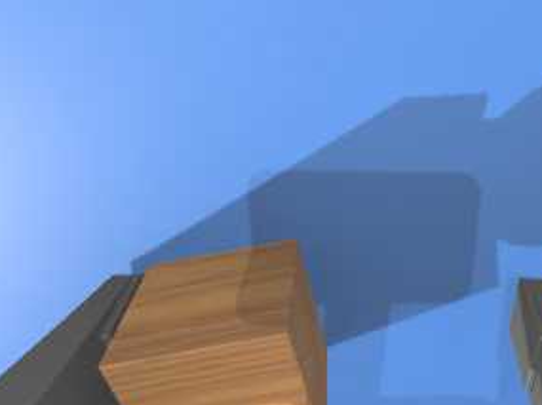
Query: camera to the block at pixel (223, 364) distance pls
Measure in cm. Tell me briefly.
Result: The distance from the camera to the block at pixel (223, 364) is 10.2 centimeters.
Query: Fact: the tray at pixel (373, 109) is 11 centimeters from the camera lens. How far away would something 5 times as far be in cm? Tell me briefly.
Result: That comes to 55 centimeters.
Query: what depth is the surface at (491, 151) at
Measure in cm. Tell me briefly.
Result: The distance between the lens and the surface at (491, 151) is 11.1 centimeters.
